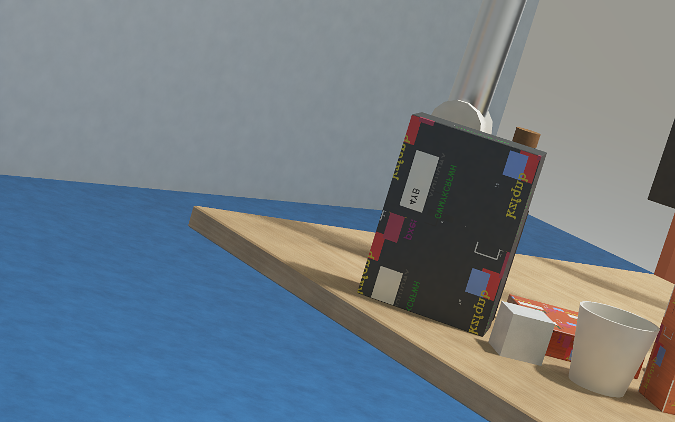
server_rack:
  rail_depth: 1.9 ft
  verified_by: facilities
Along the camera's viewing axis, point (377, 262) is 5.7 ft out.
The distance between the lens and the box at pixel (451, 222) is 5.7 ft.
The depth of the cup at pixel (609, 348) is 5.3 ft.
